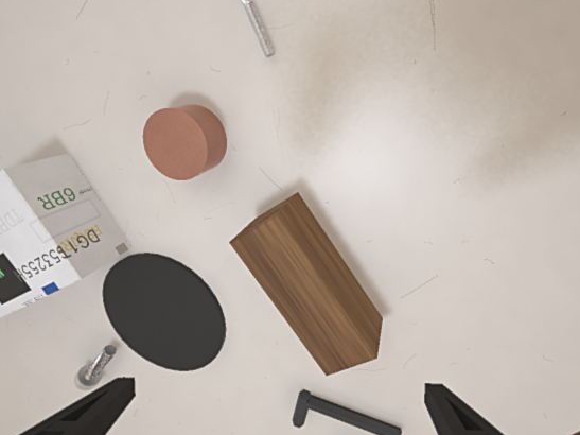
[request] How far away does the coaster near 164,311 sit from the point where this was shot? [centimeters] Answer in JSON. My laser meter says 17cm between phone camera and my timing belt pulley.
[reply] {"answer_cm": 27.7}
